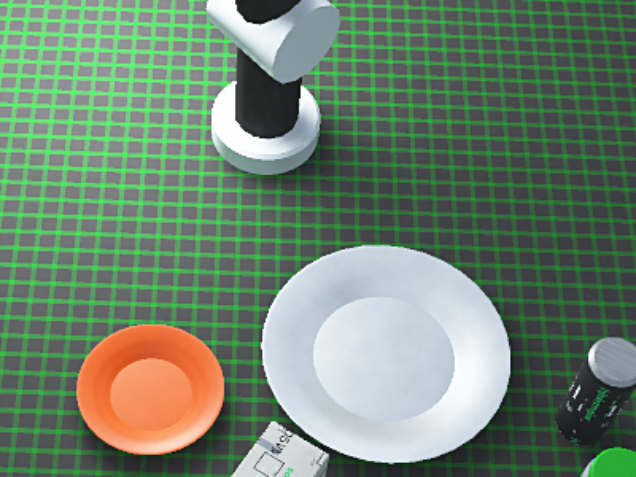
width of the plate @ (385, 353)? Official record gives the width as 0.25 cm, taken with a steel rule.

Roughly 0.25m. The 0.25 cm figure must have the wrong number or unit.

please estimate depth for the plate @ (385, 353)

1.35m

